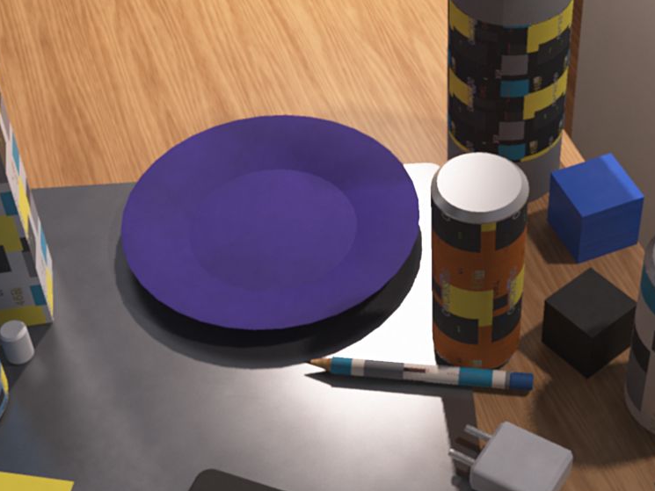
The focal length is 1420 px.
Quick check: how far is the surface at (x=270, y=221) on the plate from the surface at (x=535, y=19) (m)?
0.223 m.
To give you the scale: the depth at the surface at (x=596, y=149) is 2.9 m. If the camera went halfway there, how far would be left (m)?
1.45 m.
